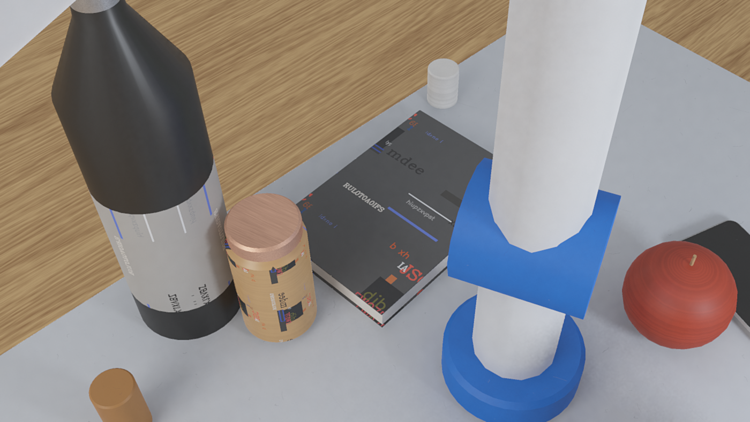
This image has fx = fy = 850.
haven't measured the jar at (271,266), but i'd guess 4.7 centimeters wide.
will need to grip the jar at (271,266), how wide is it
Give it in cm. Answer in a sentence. It's about 5.7 centimeters across.
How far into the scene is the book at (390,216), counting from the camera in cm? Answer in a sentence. I'd estimate 73.7 centimeters.
